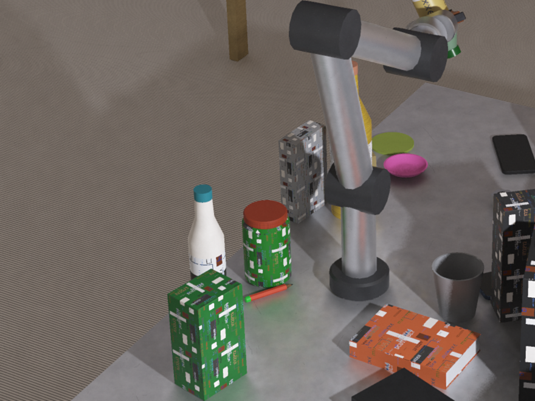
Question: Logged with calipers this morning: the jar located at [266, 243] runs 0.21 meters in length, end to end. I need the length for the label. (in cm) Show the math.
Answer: Real size ~ 21.0 cm (from the question)
There's nothing to calculate: the length is 21.0 cm.
